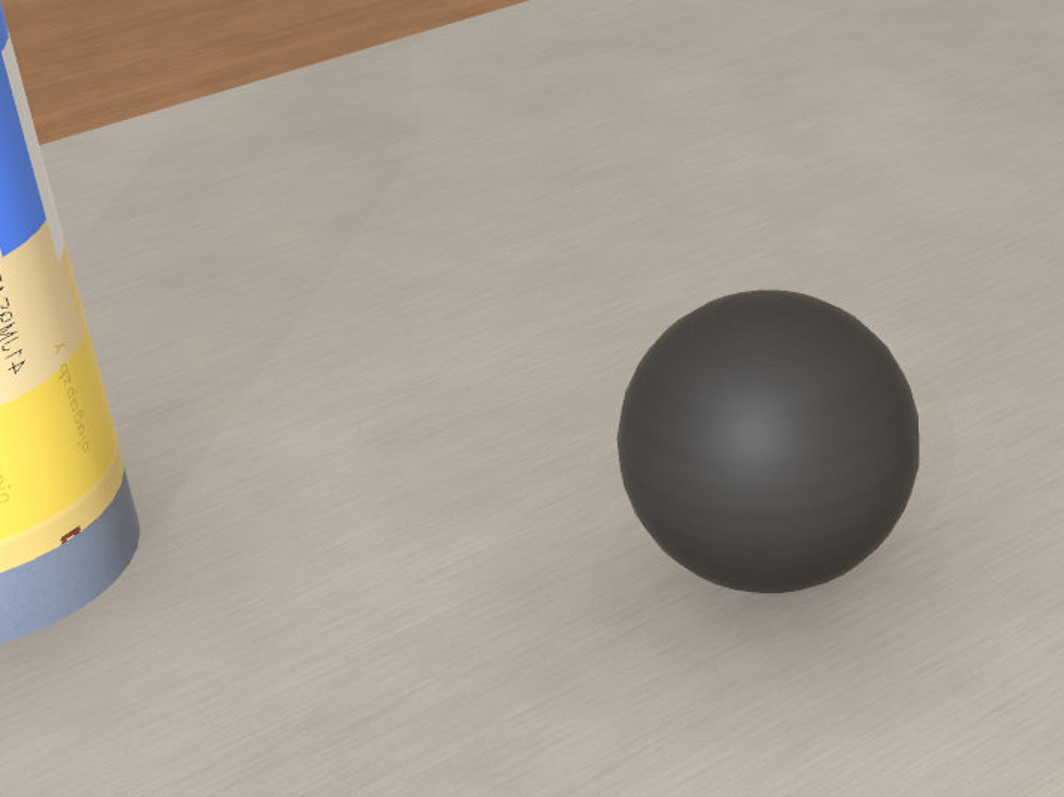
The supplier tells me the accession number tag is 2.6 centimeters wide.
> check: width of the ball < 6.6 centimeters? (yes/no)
Yes.
